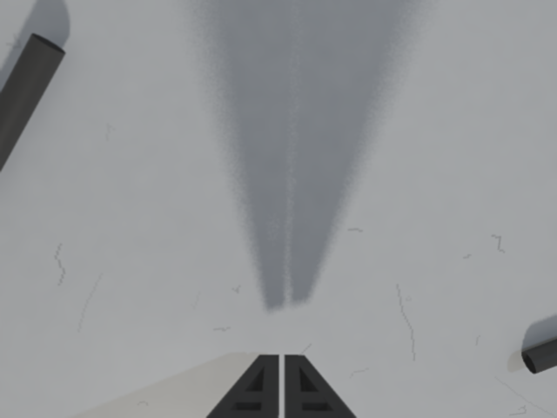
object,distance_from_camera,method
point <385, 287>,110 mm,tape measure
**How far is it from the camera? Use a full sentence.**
The camera sees point <385, 287> at a depth of 110 mm.

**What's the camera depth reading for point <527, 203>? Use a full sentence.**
The distance between the lens and point <527, 203> is 108 mm.

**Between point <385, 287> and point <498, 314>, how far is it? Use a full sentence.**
Between point <498, 314> and point <385, 287>, the distance is 32 mm.

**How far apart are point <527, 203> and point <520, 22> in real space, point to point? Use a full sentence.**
A straight line from point <527, 203> to point <520, 22> would be 40 mm long.

